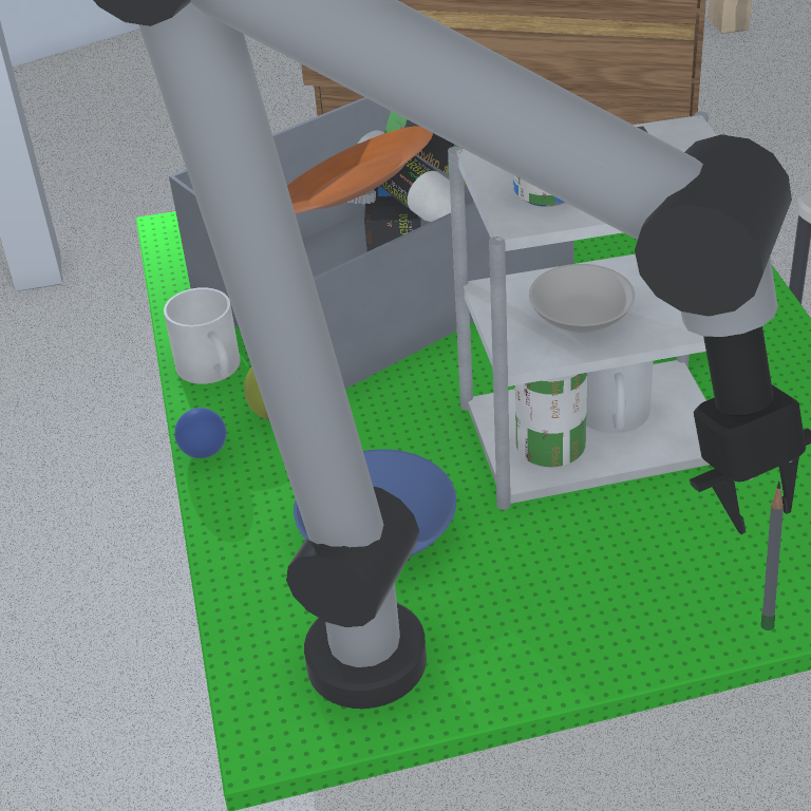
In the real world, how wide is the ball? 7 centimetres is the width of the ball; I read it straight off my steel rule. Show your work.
Actual span = 7.0 cm (given)
No estimate is needed, so the answer is 7.0 cm.
